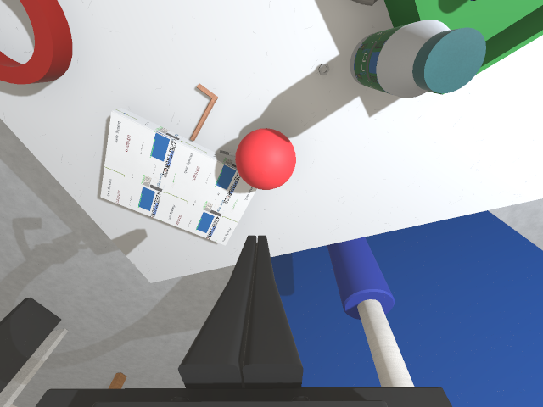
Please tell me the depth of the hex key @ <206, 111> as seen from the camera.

Approximately 25.5 centimeters

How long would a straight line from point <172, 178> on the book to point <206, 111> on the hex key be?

Approximately 9.3 centimeters

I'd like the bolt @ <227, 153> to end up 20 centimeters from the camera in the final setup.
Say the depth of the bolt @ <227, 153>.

Approximately 28.1 centimeters

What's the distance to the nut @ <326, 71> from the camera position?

Approximately 23.2 centimeters

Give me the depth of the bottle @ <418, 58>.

Approximately 12.9 centimeters

